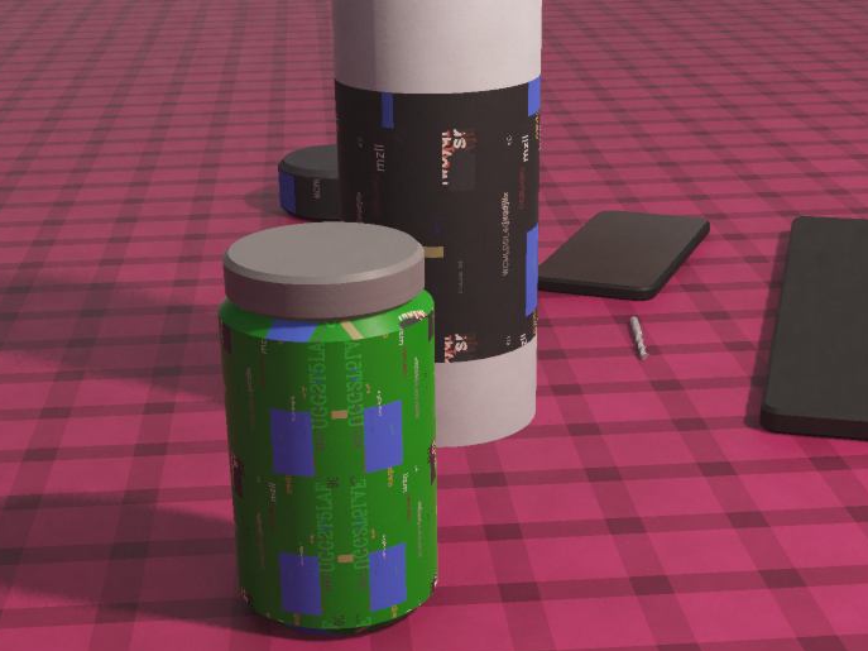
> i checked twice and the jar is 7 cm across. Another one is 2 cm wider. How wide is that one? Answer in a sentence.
That comes to 9 cm.
